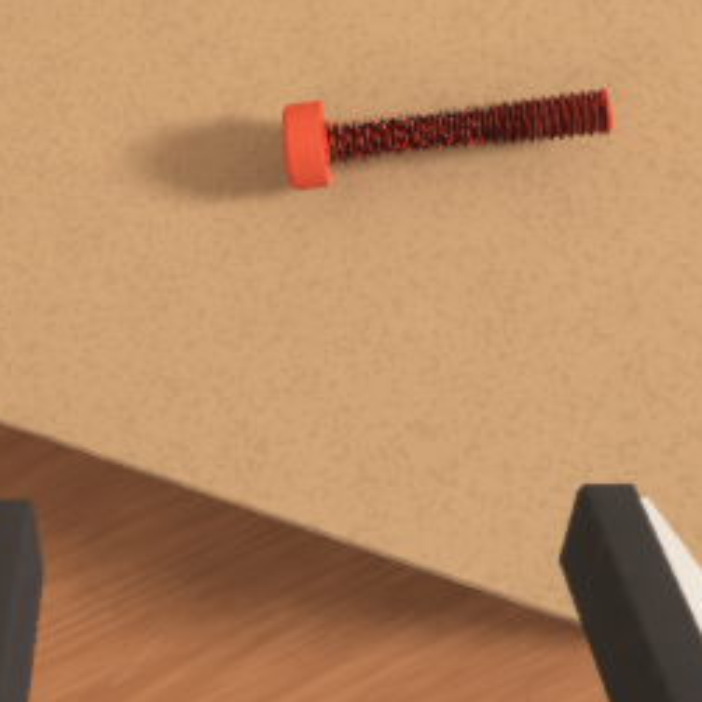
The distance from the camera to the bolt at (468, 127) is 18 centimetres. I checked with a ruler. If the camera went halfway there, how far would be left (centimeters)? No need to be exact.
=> 9
